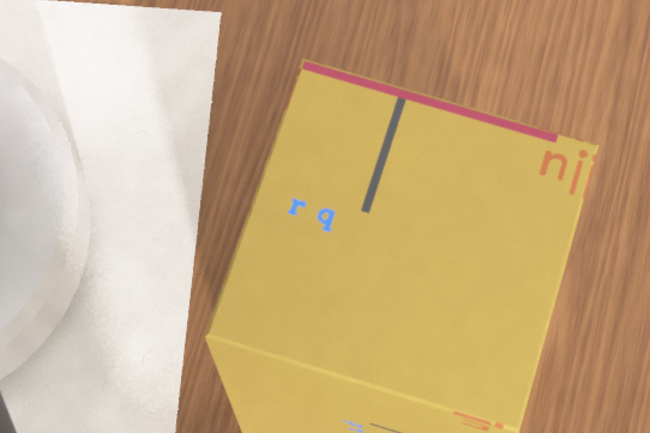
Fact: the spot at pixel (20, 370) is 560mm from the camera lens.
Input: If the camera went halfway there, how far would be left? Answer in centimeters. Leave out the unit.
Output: 28
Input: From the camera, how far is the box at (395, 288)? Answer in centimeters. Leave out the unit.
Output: 36.2
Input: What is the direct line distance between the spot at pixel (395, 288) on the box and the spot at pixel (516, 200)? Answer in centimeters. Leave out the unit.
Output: 3.8
